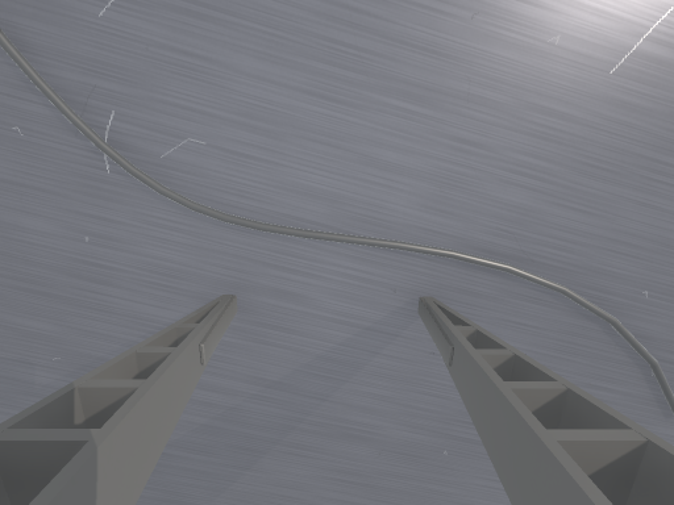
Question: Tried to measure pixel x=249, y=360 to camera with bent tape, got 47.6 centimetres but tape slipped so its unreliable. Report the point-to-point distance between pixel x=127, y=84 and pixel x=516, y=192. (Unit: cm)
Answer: My estimate is 13.1 centimeters.

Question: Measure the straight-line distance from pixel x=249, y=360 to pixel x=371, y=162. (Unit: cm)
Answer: They're about 9.1 centimeters apart.

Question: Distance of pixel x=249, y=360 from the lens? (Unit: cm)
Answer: Maybe 13.4 centimeters.

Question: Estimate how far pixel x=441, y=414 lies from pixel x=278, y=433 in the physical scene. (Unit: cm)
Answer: Estimated: 7.2 centimeters.

